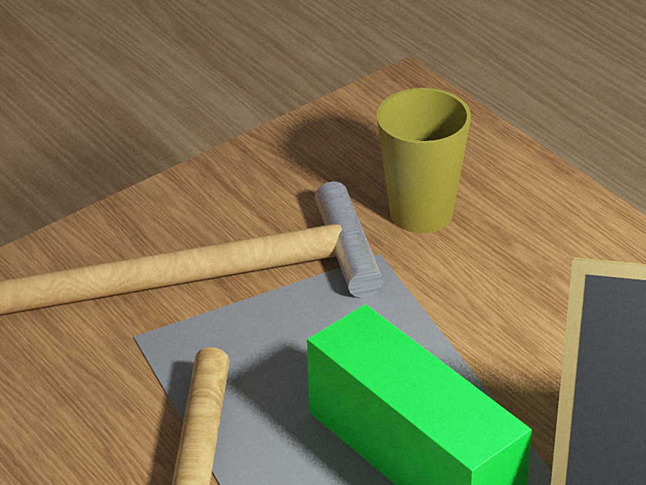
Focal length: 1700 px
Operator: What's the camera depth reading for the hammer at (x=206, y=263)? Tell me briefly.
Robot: About 127.7 centimeters.
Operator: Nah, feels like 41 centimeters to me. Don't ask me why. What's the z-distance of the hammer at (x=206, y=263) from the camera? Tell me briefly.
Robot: Maybe 127.7 centimeters.
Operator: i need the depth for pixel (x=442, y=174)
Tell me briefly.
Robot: Roughly 129 centimeters from the viewpoint.
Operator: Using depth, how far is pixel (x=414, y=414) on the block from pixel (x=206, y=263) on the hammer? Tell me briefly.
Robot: roughly 26 centimeters
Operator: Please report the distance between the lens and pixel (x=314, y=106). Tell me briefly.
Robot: Roughly 146.6 centimeters.
